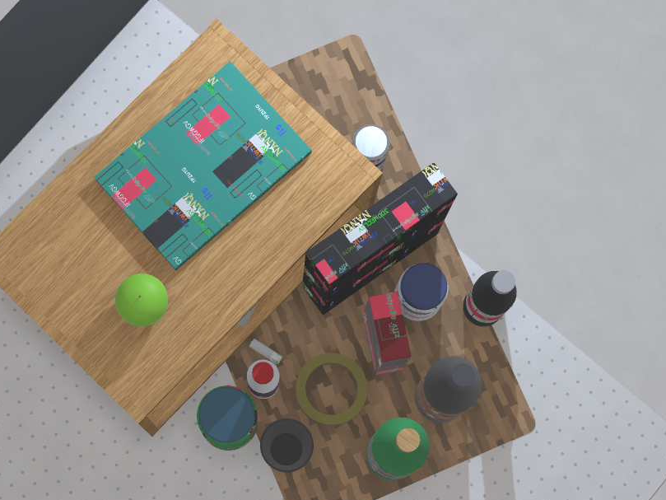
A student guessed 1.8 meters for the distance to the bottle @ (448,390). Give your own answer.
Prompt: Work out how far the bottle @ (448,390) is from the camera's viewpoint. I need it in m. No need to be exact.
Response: 2.2

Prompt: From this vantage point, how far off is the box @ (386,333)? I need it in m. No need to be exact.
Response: 2.3

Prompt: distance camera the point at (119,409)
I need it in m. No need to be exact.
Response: 2.4

